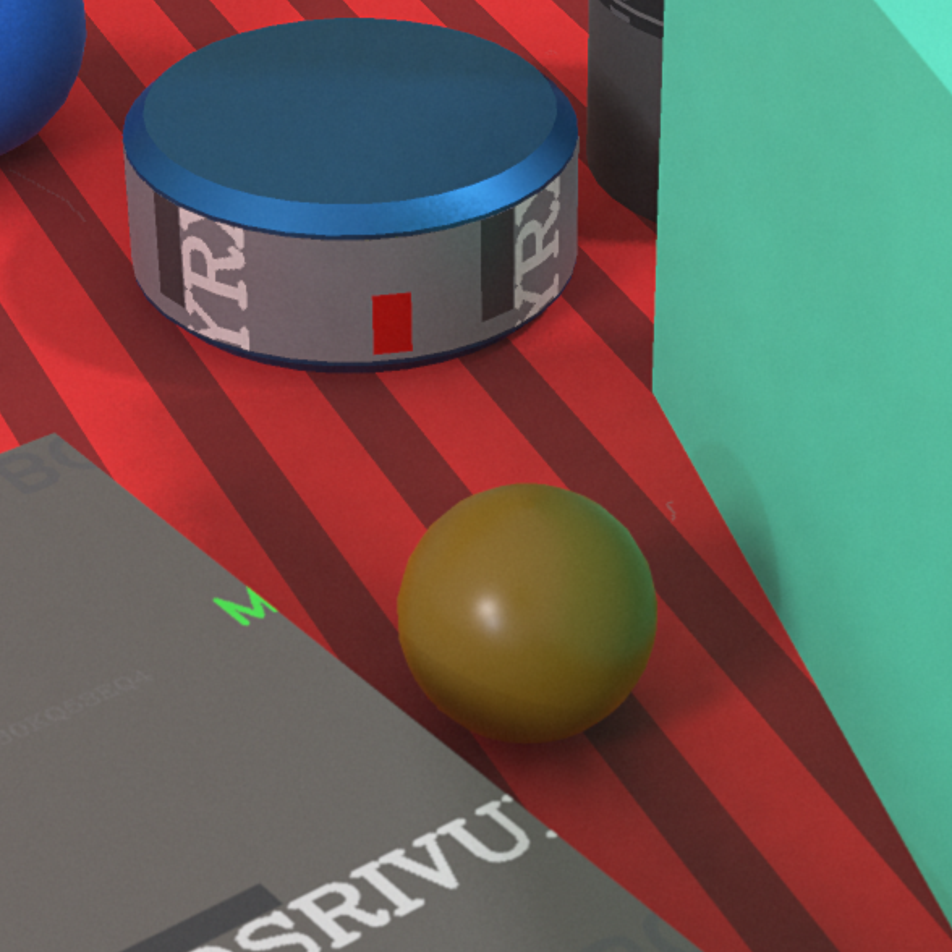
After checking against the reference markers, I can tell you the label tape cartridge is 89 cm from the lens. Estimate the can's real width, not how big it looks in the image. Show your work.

Distance from the camera ≈ 57.6 cm
Opposite edges: (127, 195), (577, 195)
Span in pixels = 577 − 127 = 450 px
Focal length ≈ 3130 px
Physical span = distance from the camera × span in pixels ÷ focal length = 57.6 × 450 ÷ 3130 = 8.3 cm
